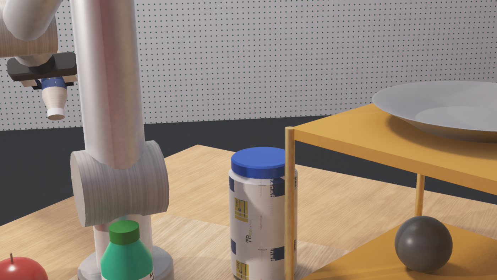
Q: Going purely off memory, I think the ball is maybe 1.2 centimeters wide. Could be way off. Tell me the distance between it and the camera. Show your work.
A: Actual span ≈ 6.5 cm
Edge pixels: (394, 244), (452, 244)
Span in pixels = 452 - 394 = 58 px
Focal length ≈ 610 px
Depth = focal length · actual span / span in pixels = 610 · 6.5 / 58 = 68.4 cm
